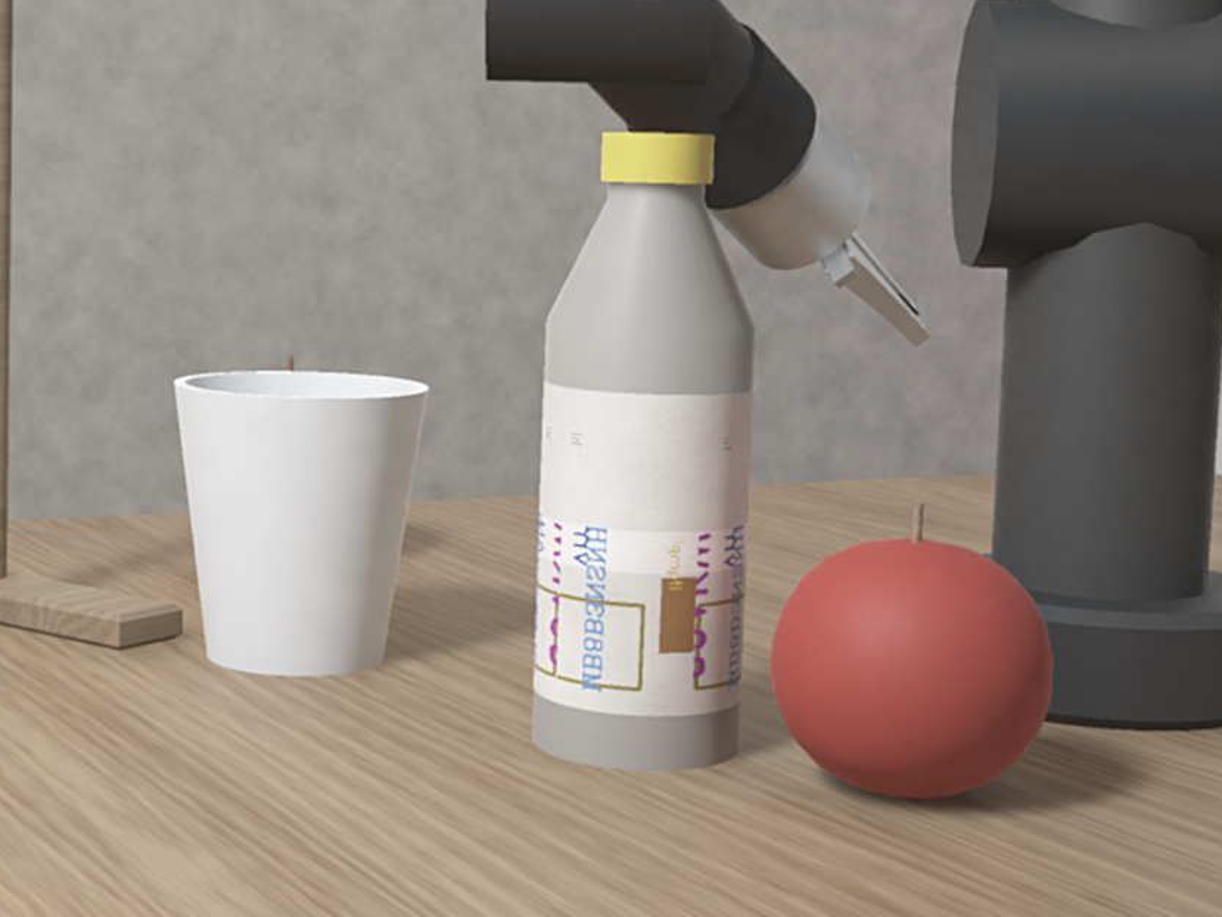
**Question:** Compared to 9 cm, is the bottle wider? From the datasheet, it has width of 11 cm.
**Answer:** Yes.

